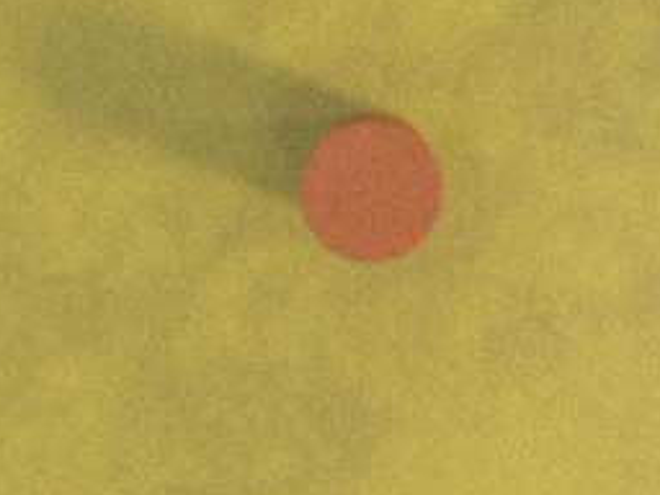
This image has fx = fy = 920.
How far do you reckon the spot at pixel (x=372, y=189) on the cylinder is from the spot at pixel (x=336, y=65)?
4.8cm
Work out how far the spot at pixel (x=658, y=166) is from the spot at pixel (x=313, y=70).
8.5cm
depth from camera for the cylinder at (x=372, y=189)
17.7cm
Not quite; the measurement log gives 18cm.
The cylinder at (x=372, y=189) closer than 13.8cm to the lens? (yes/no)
no
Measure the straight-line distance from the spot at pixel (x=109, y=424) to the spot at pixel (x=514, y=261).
10.7cm
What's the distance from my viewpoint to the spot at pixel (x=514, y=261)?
22.2cm
